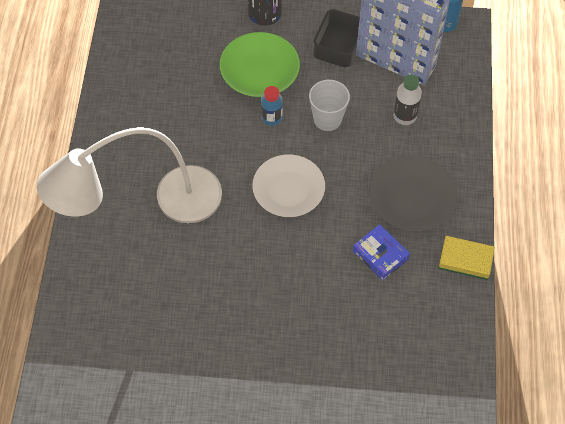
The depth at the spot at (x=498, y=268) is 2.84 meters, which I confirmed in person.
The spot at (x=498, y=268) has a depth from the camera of 2.84 meters.
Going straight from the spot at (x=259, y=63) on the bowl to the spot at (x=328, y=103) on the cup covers 0.18 meters.
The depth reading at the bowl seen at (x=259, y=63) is 2.35 meters.
